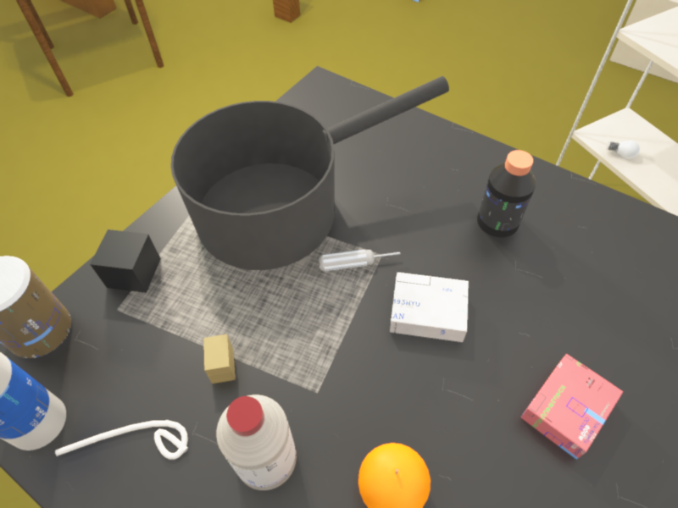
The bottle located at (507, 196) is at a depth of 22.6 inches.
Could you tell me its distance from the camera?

22.6 inches

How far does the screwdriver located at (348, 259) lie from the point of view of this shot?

roughly 23.4 inches

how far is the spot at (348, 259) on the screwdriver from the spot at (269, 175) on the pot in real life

roughly 7 inches

